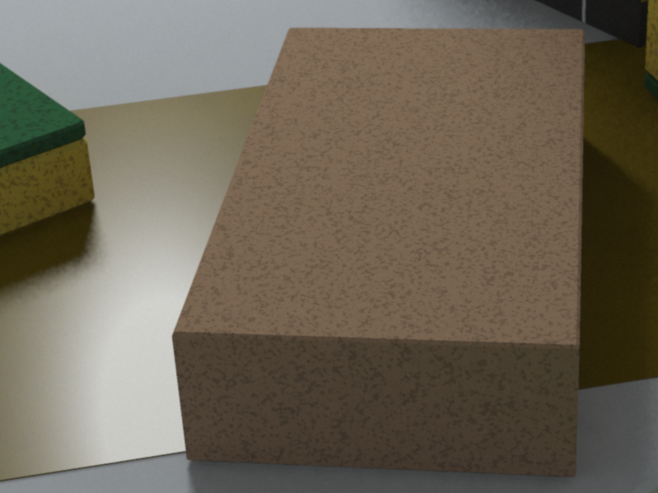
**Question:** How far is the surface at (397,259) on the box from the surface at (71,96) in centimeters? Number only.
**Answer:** 22.6

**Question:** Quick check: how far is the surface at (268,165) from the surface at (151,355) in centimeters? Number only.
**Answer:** 6.4

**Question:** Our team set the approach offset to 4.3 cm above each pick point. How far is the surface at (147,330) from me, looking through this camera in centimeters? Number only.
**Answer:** 48.4

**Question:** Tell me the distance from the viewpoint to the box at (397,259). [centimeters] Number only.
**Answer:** 43.4

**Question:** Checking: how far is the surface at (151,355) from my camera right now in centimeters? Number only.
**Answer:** 47.3

